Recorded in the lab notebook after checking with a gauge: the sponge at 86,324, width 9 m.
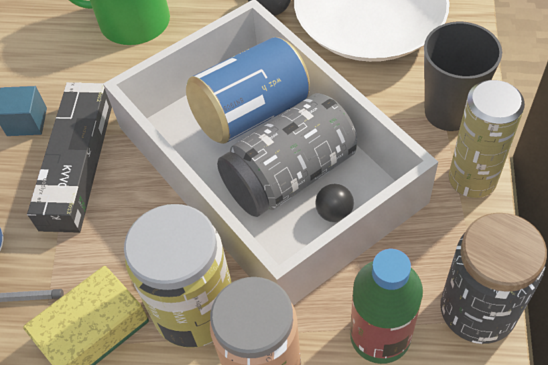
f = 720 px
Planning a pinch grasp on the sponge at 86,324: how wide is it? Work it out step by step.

9 m can't be right, so I'll go by the picture.
Distance from the camera ≈ 66.1 cm
Edges: (45, 356), (127, 290)
Span in pixels = sqrt((127 - 45)^2 + (356 - 290)^2) = 105 px
Actual span = distance from the camera * span in pixels / focal length = 66.1 * 105 / 720 = 9.6 cm
